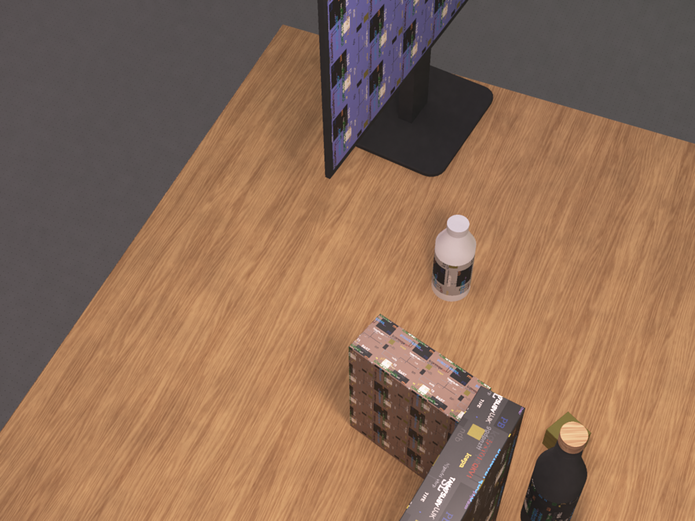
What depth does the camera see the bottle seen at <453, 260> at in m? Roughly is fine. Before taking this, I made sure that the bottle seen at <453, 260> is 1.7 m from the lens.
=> 1.7 m
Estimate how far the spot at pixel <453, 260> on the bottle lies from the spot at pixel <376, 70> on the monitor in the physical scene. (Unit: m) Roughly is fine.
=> 0.3 m
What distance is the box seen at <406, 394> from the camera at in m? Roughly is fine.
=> 1.4 m
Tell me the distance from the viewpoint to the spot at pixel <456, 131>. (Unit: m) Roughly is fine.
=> 2 m
